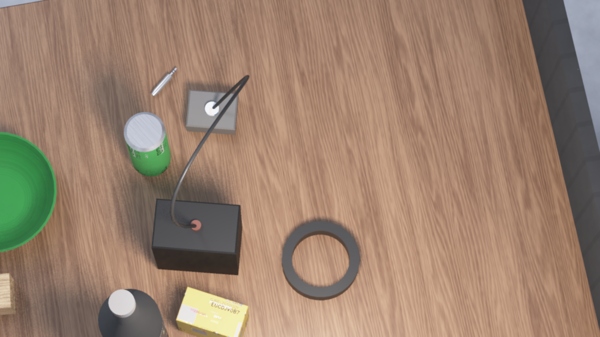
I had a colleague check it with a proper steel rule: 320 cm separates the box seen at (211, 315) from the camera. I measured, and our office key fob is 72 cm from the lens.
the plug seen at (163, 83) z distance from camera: 342 cm
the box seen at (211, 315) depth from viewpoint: 320 cm
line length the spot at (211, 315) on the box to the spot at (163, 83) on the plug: 48 cm
